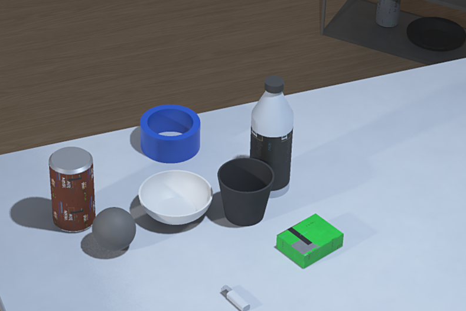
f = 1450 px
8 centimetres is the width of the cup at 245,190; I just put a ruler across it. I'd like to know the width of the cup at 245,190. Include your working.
Physical size ≈ 8.0 cm (your figure)
So the width is 8.0 cm.
